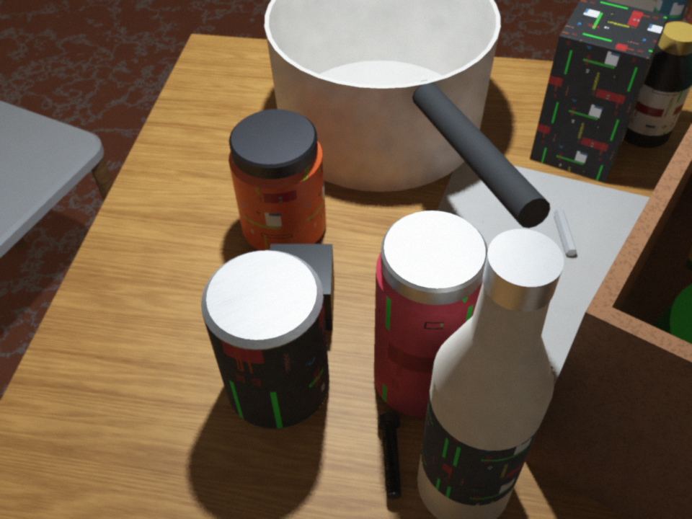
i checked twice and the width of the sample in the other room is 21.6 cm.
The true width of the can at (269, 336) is 7.1 cm.
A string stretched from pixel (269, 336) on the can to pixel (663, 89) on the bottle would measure 42.5 cm.
